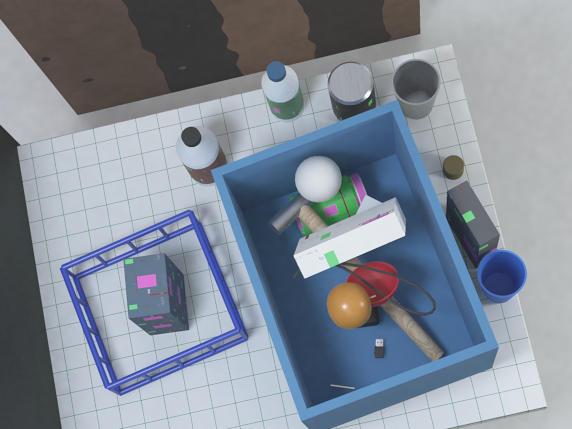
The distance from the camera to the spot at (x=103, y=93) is 2.83 meters.
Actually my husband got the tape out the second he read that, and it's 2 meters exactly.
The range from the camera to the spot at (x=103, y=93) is 2 meters.
